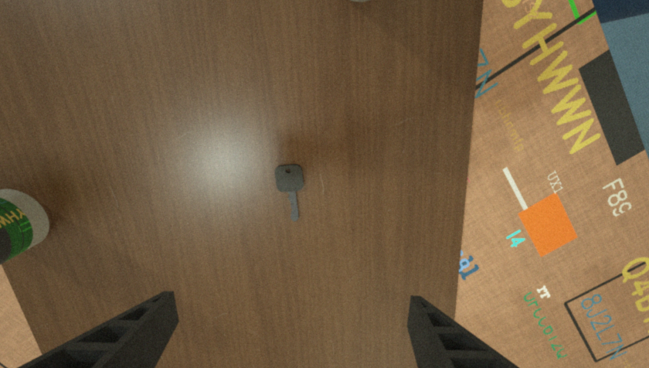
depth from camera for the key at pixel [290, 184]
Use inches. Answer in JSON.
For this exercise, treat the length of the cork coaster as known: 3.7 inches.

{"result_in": 9.4}

